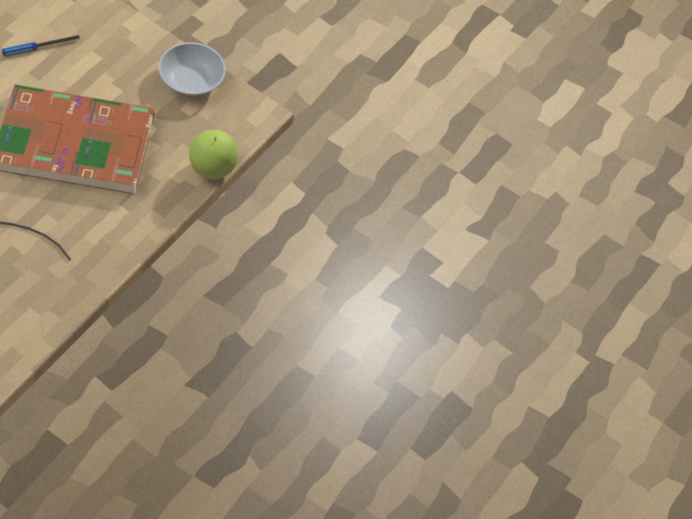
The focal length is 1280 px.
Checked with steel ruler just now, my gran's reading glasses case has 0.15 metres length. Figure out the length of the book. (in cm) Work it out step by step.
Depth ≈ 205.7 cm
Endpoints: (1, 126), (145, 151)
Size in the image = √((145 - 1)² + (151 - 126)²) = 146 px
Physical size = depth × size in the image / focal length = 205.7 × 146 / 1280 = 23.5 cm
